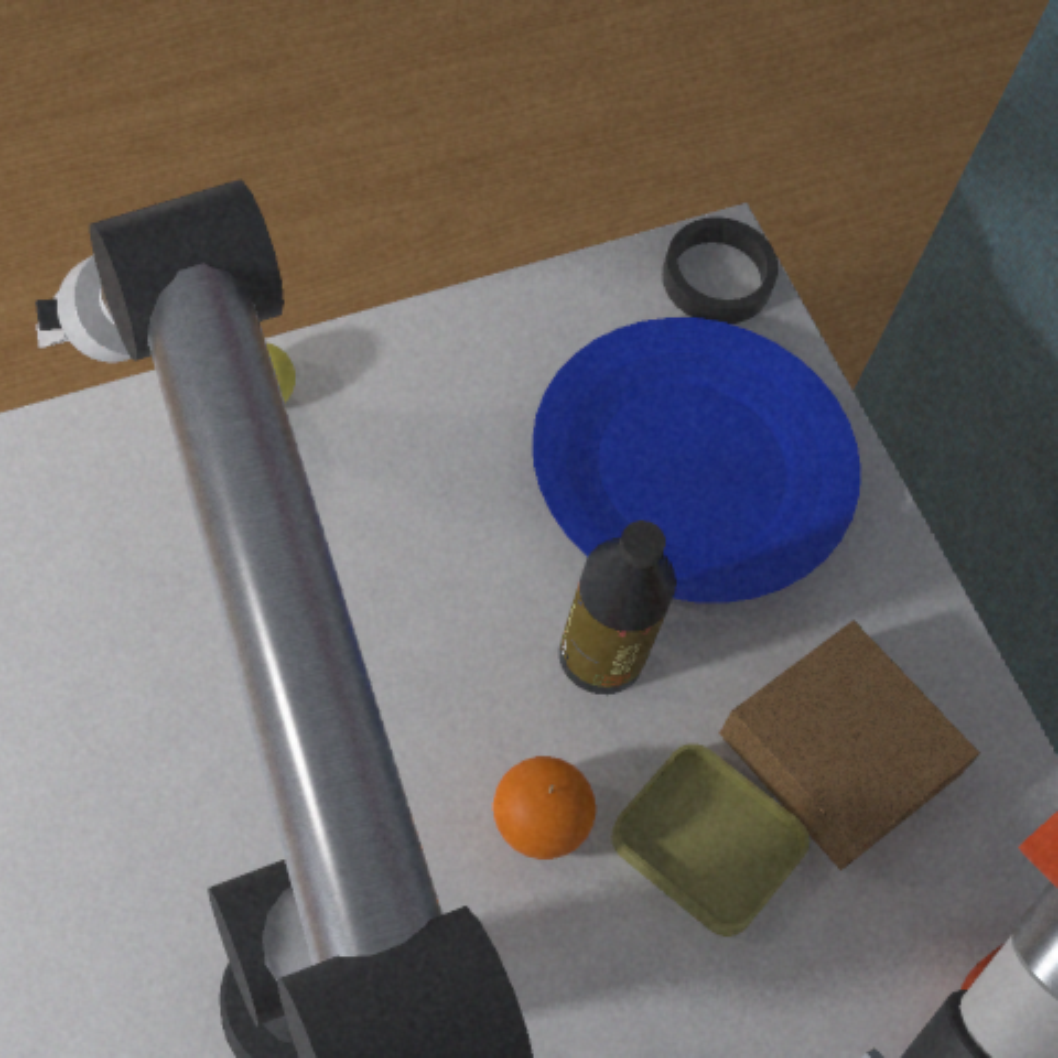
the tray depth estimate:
4.5 feet
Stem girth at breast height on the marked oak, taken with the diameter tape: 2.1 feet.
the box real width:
0.4 feet
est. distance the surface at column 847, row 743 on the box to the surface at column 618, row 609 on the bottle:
0.7 feet
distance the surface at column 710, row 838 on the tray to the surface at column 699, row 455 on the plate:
1.1 feet
